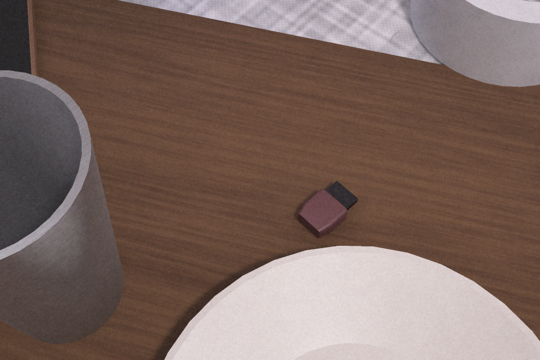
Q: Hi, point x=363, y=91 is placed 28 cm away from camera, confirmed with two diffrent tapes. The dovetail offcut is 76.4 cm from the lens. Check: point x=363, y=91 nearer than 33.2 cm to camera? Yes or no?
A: Yes
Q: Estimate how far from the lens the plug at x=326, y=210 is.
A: About 24.3 cm
